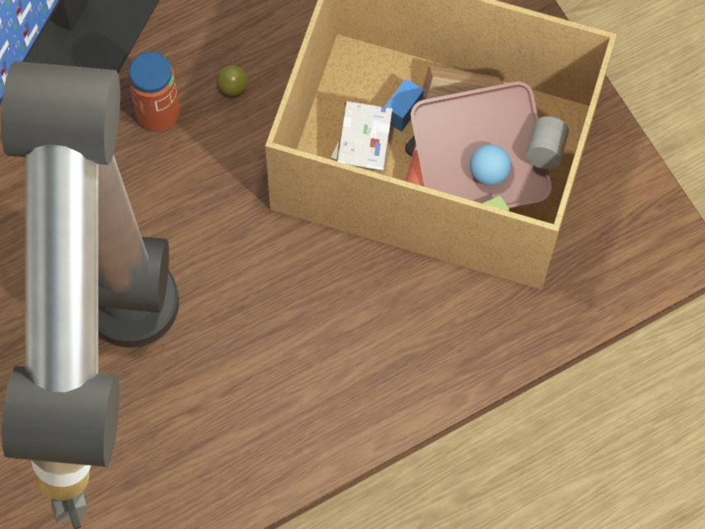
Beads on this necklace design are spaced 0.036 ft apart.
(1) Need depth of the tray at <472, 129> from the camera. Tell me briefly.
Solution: I'd estimate 9.3 ft.
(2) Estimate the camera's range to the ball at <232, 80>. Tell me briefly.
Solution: That's 9.5 ft.
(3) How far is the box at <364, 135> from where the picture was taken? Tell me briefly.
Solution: It's about 9.3 ft away.
